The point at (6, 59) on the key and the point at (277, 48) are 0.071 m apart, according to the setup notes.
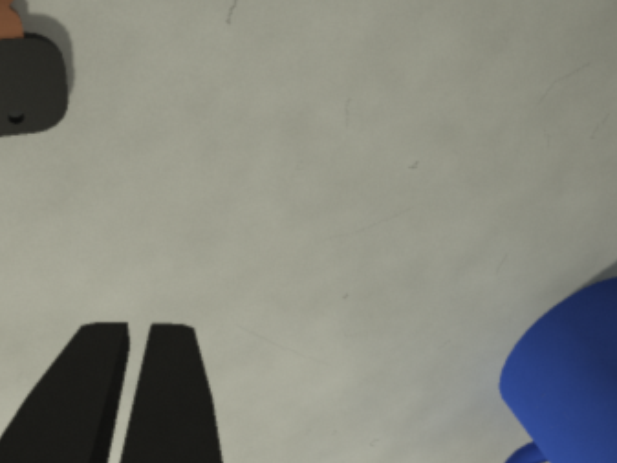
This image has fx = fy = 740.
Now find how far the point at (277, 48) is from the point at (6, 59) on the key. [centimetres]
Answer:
7.1
